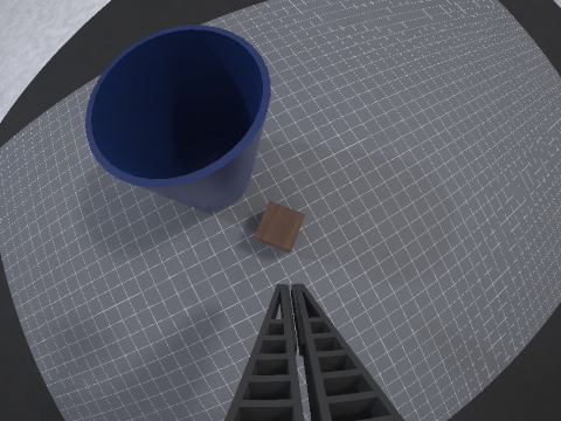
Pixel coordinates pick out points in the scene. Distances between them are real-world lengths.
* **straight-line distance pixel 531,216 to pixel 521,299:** 7 cm.
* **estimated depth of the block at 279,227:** 17 cm.
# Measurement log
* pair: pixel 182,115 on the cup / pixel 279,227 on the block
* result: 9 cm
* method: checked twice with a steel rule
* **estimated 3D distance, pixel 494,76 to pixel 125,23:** 38 cm.
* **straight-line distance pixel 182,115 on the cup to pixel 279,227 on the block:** 9 cm.
